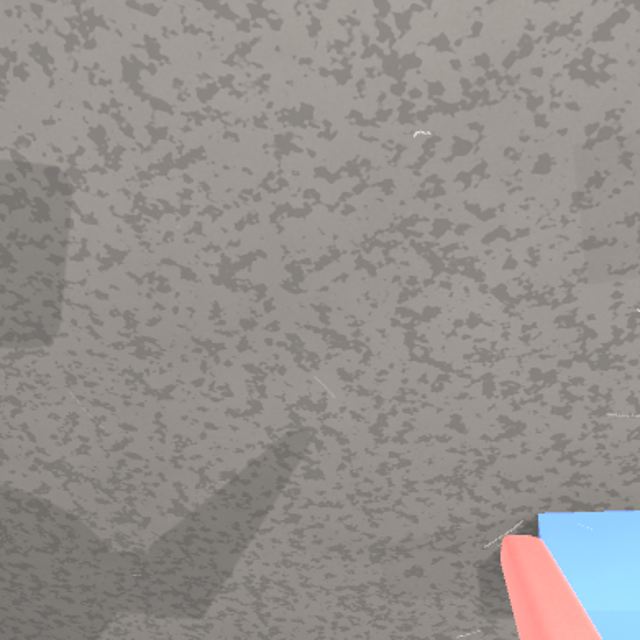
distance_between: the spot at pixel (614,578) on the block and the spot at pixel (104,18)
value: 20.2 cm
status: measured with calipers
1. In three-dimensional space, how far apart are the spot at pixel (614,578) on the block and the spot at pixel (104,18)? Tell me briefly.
Straight line: 20.2 cm.
